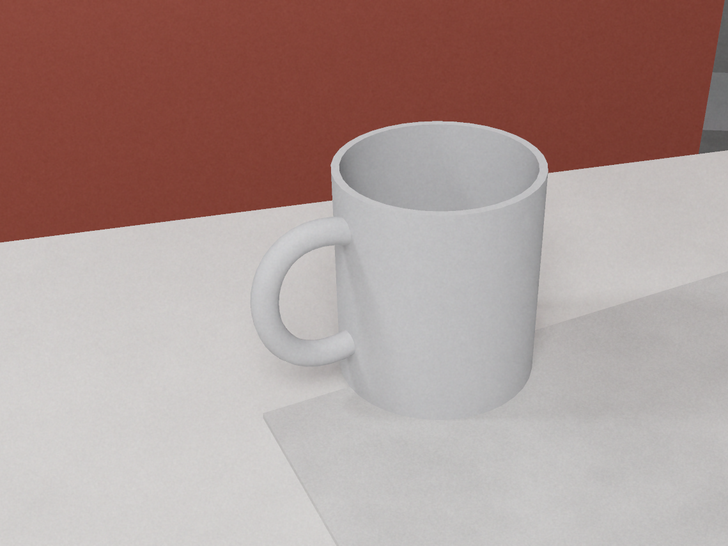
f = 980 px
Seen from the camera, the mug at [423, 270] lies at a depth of 33 cm.
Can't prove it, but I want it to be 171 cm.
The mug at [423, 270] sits 33 cm from the camera.
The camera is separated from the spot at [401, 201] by 39 cm.
